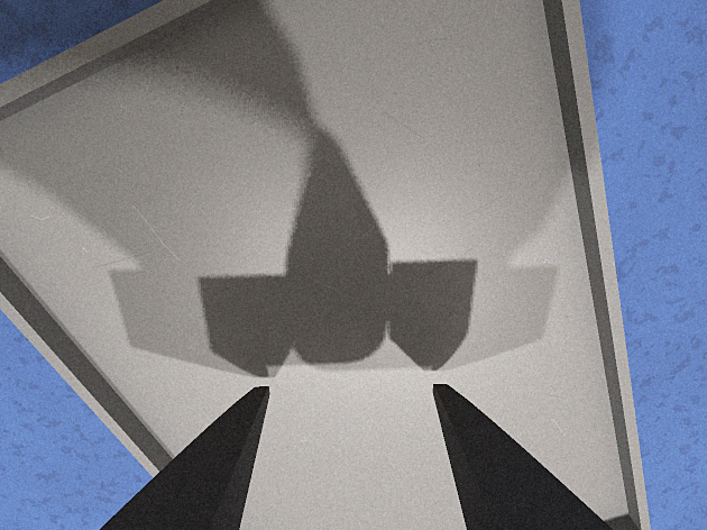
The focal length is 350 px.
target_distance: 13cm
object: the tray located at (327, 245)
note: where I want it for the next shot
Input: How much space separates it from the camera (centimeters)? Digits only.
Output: 11.6
